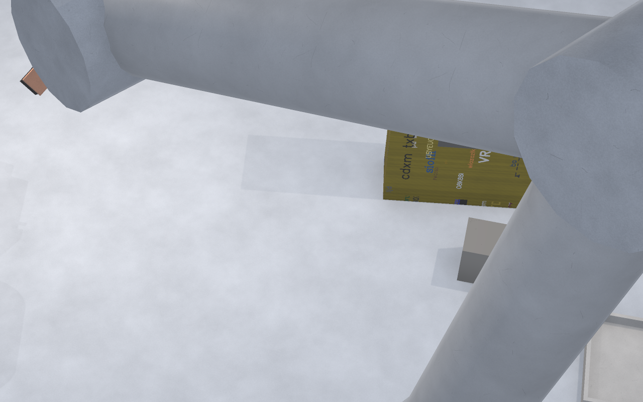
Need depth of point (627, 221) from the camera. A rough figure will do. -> It's 23 in away.
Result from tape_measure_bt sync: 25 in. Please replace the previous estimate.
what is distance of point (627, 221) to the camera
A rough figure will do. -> Using the given value, 25 in.
